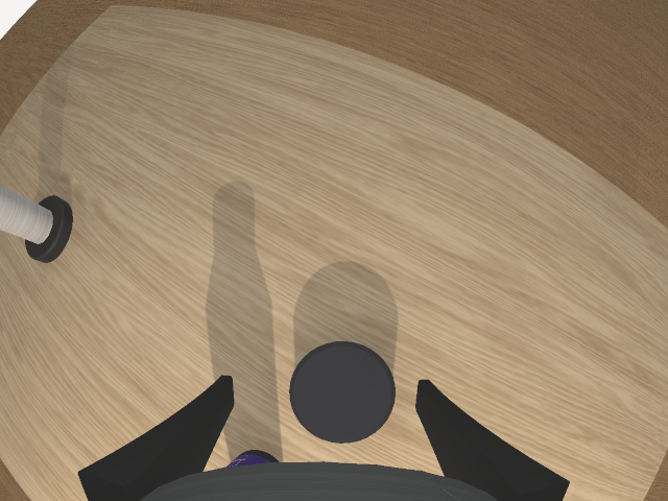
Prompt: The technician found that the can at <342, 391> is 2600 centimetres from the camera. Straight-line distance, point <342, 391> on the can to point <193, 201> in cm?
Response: Just about 24.4 centimetres.

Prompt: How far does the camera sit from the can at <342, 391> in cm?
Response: About 24.8 centimetres, going by the photo. Is 2600 centimetres a typo?

